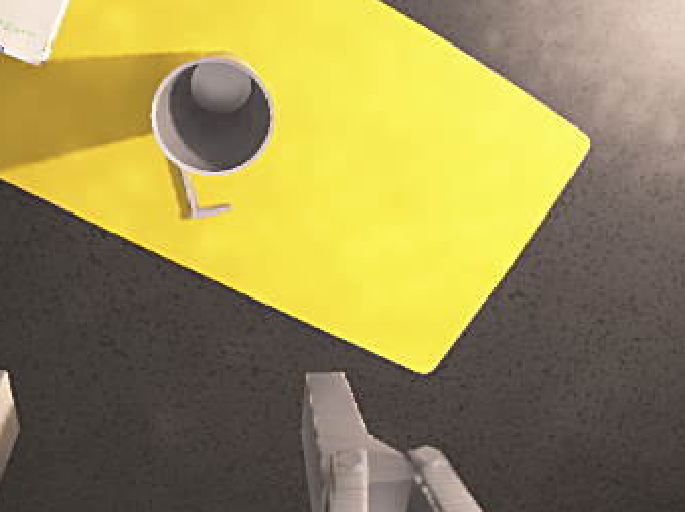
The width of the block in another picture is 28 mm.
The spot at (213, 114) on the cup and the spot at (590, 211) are 346 mm apart.
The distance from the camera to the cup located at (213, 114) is 491 mm.
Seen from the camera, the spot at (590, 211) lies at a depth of 579 mm.
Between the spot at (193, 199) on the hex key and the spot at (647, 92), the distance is 407 mm.
